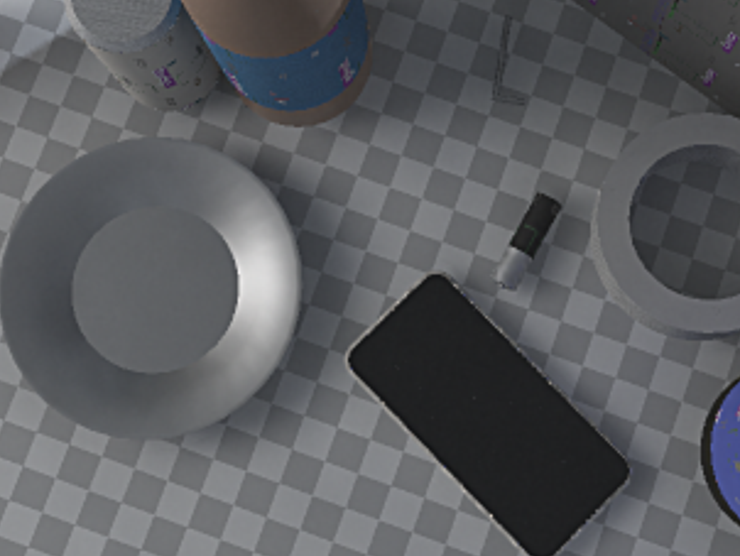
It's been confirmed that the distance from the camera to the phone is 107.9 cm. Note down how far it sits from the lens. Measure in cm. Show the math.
Distance = 107.9 cm (from the question)
There's nothing to calculate: the depth is 107.9 cm.
